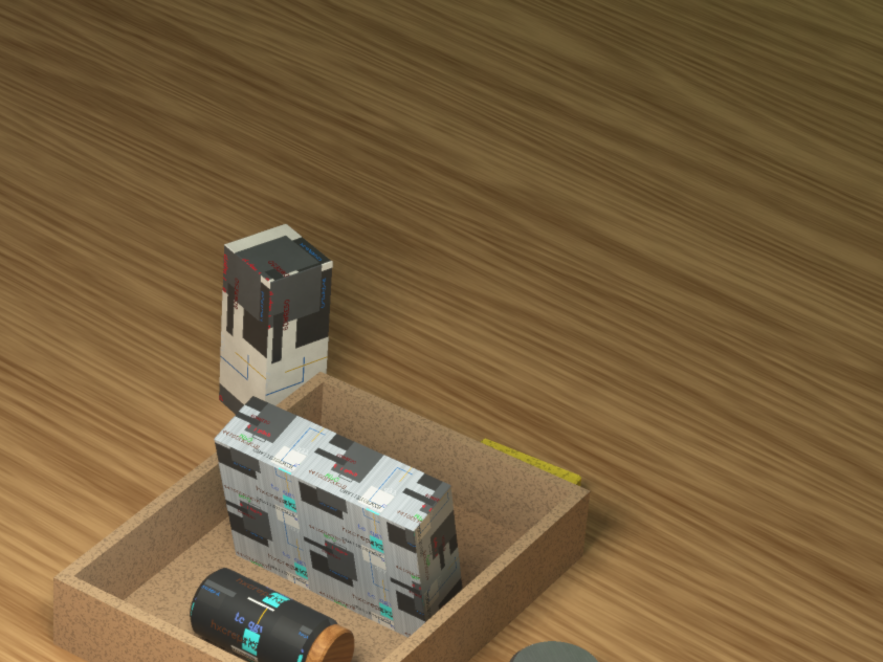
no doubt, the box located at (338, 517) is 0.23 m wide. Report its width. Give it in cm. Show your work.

Physical size = 23.0 cm (from the question)
Answer: 23.0 cm
